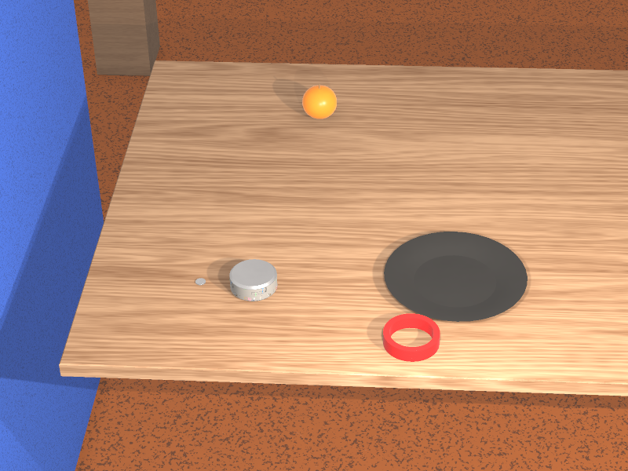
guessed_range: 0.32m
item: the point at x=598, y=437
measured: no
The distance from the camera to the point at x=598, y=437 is 3.23m.
